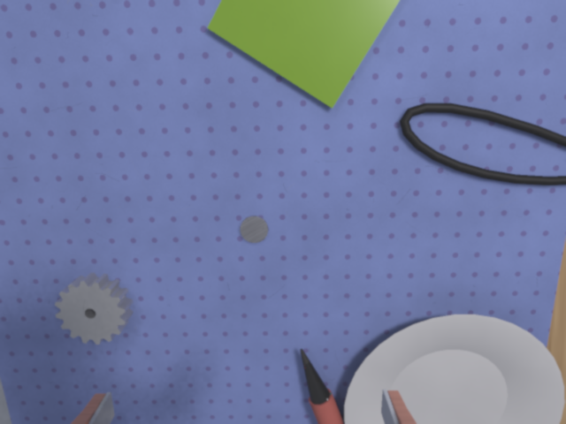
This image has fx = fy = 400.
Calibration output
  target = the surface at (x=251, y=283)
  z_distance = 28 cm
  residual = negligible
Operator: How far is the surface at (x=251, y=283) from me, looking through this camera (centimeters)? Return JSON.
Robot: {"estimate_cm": 28}
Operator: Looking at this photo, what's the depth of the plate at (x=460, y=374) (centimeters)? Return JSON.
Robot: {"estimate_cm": 29.2}
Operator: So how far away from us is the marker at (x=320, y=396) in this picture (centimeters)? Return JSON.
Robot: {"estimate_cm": 28.6}
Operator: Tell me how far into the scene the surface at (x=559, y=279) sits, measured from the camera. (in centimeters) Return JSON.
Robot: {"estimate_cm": 27.6}
